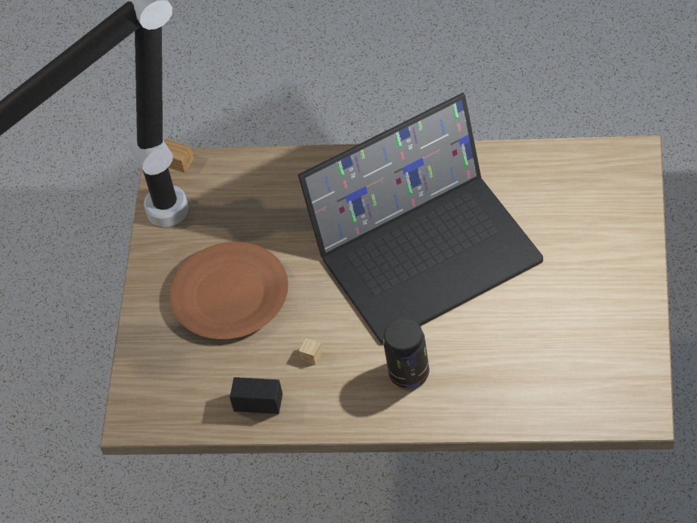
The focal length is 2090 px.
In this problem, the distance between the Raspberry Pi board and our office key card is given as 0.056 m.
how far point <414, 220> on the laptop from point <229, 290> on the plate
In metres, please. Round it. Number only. 0.4
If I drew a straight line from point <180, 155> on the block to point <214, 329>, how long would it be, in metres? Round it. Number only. 0.4
